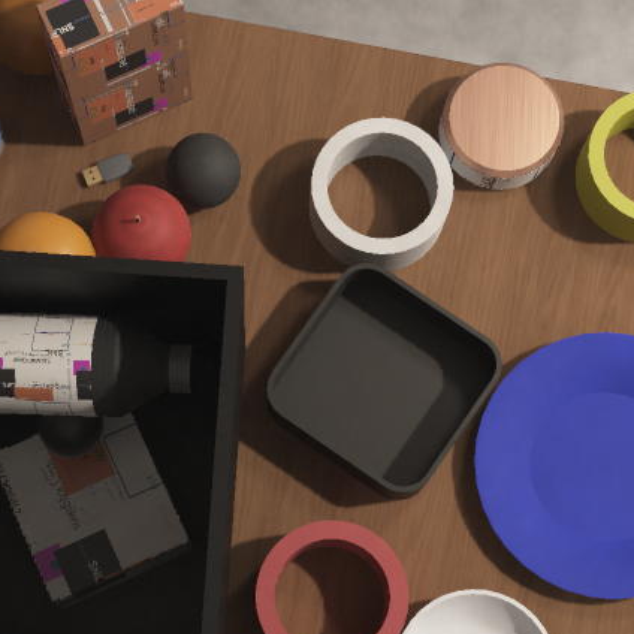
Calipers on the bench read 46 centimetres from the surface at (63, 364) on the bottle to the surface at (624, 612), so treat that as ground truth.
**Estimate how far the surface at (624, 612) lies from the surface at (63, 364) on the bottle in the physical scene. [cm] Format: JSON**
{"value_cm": 46}

